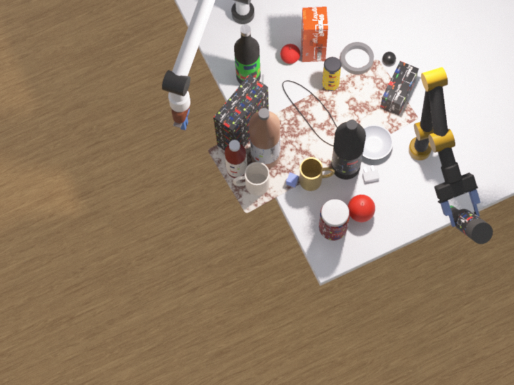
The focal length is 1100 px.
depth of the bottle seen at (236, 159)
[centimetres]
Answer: roughly 315cm
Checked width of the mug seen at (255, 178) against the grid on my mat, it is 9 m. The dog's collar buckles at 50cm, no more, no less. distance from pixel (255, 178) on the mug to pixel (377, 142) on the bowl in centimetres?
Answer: roughly 38cm
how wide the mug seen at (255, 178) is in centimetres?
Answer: It looks closer to 9cm, so I'd double-check that 9 m.
